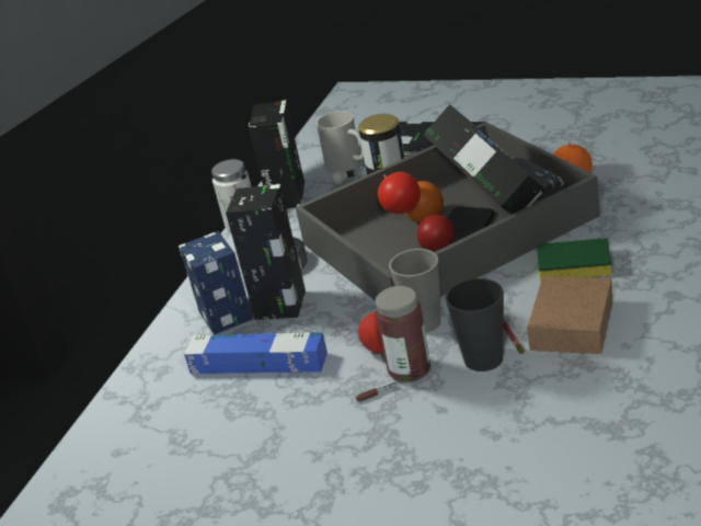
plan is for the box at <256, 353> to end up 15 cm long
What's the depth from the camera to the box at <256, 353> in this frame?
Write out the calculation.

True size ≈ 21.2 cm
Edges: (184, 355), (326, 352)
Apparent size = √((326 - 184)² + (355 - 352)²) = 142 px
Focal length ≈ 1160 px
Distance = focal length · true size / apparent size = 1160 · 21.2 / 142 = 173.2 cm
